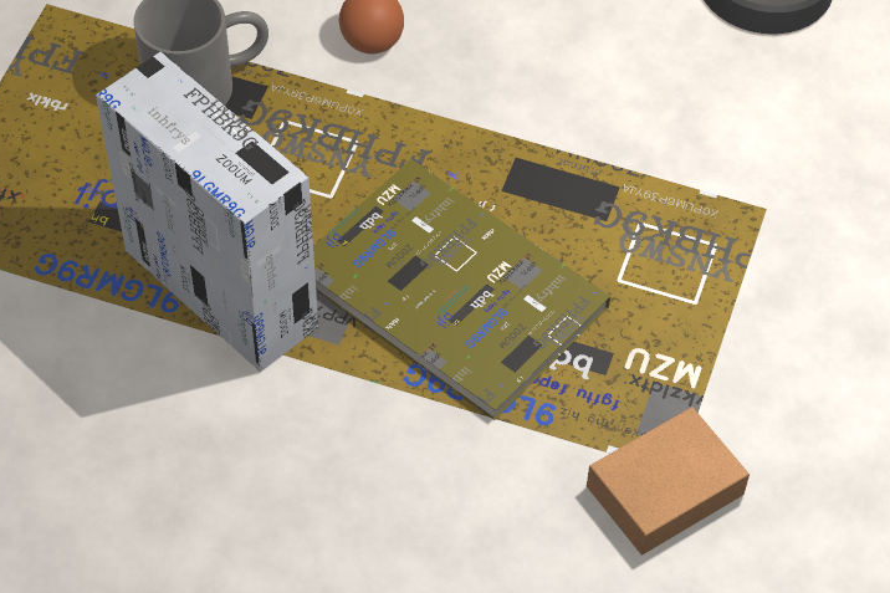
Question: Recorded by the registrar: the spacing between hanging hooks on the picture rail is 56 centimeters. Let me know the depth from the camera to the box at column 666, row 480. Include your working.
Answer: Real size ≈ 10.6 cm
Opposite edges: (609, 514), (724, 445)
Size in pixels = √((724 − 609)² + (514 − 445)²) = 134 px
Focal length ≈ 2070 px
Depth = focal length × real size ÷ size in pixels = 2070 × 10.6 ÷ 134 = 163.7 cm
